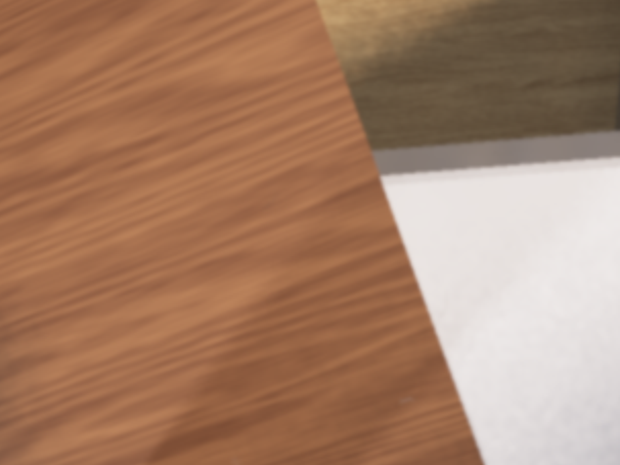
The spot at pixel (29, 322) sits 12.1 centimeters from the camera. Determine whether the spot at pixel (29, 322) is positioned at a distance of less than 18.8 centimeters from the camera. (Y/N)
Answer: Y.
